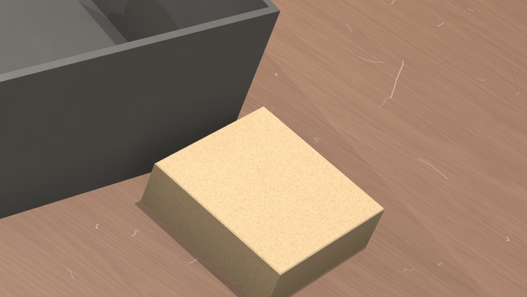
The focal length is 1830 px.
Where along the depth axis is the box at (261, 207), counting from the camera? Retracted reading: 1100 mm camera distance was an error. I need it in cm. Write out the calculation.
Real span ~ 11.6 cm
Endpoints: (193, 143), (331, 267)
Apparent span = sqrt((331 - 193)**2 + (267 - 143)**2) = 186 px
Distance = focal length * real span / apparent span = 1830 * 11.6 / 186 = 114.1 cm
